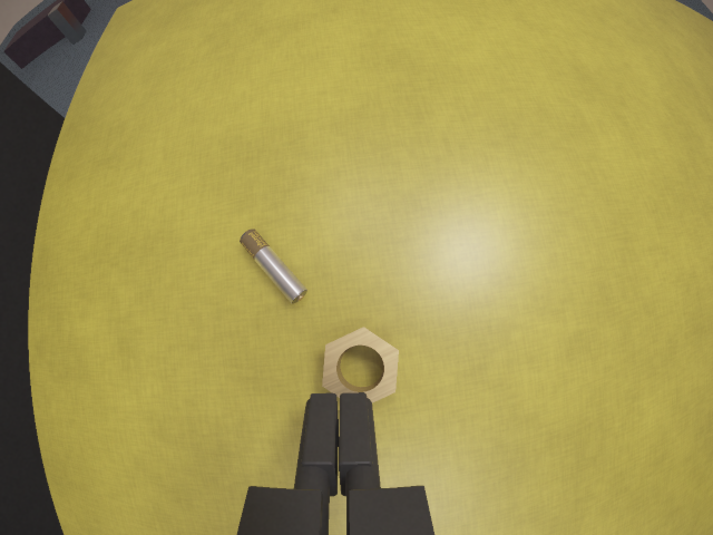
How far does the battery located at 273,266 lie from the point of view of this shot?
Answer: 16cm.
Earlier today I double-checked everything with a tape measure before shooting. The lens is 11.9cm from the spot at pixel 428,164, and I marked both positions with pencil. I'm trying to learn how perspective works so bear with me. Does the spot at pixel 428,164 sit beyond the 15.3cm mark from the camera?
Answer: No.
